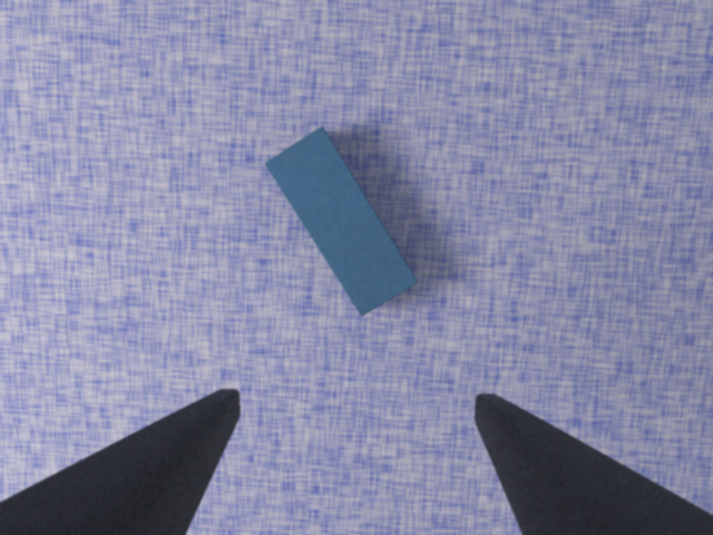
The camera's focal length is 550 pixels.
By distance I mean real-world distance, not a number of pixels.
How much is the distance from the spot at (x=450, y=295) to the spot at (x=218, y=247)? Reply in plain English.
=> Straight-line distance, the spot at (x=450, y=295) to the spot at (x=218, y=247): 11.7 cm.
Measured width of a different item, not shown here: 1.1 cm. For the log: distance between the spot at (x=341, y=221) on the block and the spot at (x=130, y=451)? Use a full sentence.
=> The spot at (x=341, y=221) on the block and the spot at (x=130, y=451) are 15.3 cm apart.
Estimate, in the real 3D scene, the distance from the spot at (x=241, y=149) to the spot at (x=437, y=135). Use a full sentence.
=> The straight-line distance between the spot at (x=241, y=149) and the spot at (x=437, y=135) is 9.4 cm.
